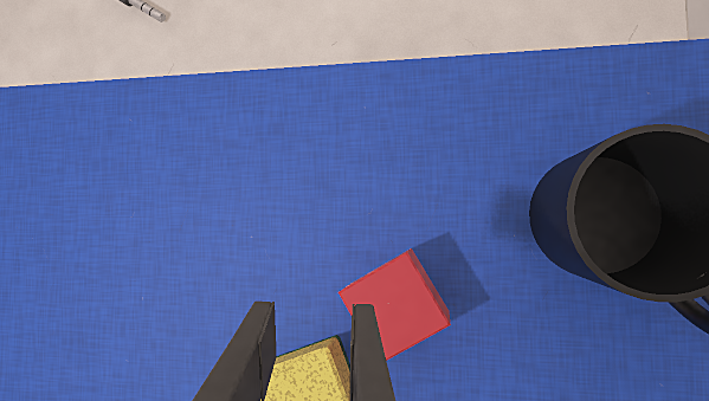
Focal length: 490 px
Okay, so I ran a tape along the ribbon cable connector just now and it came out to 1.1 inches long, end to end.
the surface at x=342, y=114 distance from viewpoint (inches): 12.7
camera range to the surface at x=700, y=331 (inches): 11.1
